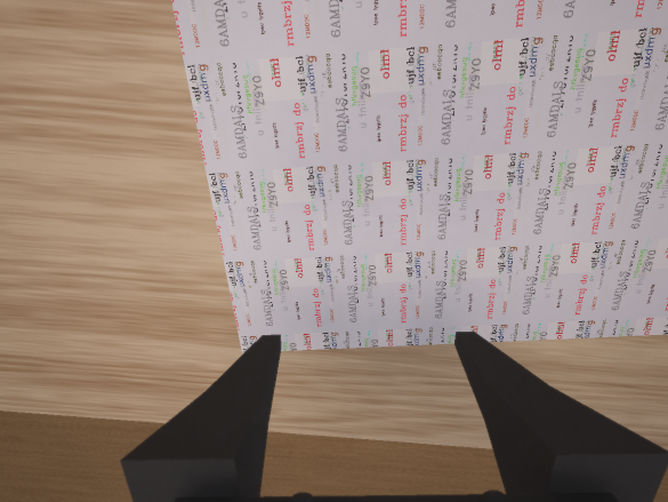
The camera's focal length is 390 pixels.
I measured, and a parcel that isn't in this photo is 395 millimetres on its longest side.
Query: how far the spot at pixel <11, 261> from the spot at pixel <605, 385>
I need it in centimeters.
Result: 36.8cm.
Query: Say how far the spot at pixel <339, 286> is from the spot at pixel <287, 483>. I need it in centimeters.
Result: 165.7cm.
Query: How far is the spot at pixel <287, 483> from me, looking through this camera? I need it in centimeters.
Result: 158.9cm.
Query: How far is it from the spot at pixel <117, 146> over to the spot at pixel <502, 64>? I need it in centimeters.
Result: 19cm.
